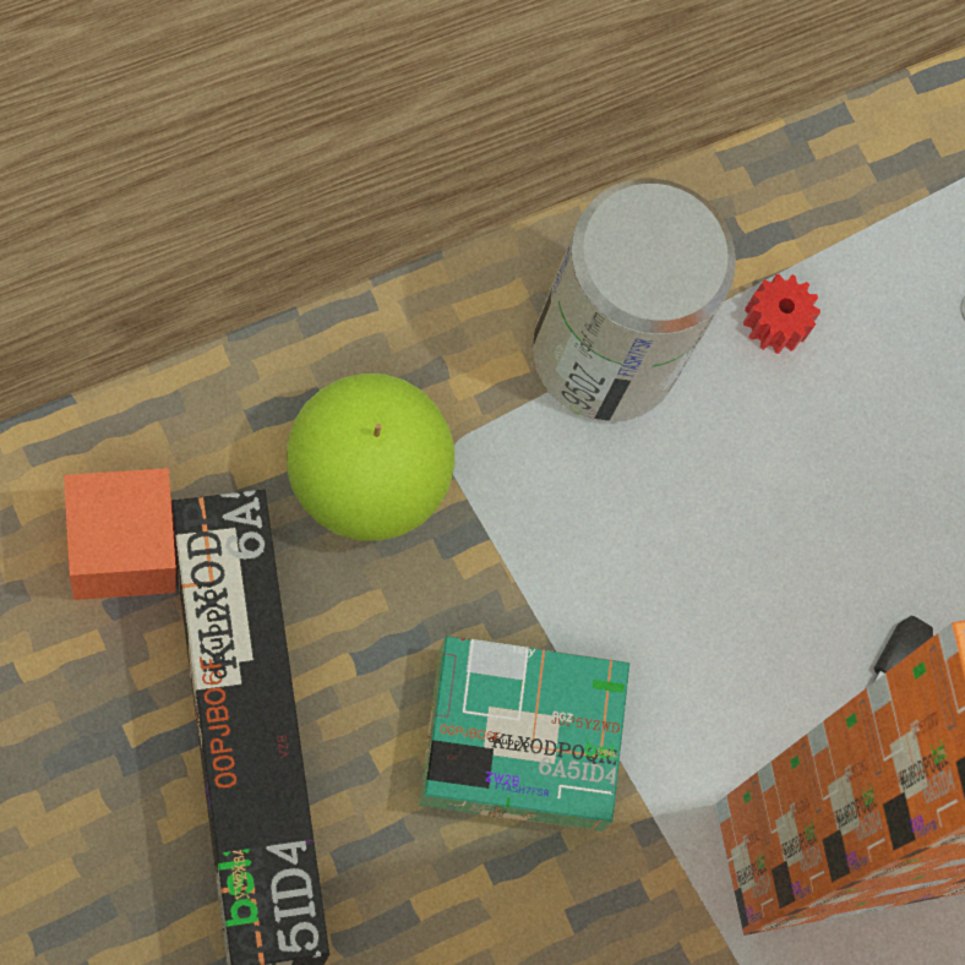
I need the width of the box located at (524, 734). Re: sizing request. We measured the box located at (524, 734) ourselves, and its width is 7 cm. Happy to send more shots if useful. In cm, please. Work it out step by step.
True size = 7.0 cm (as stated)
Answer: 7.0 cm
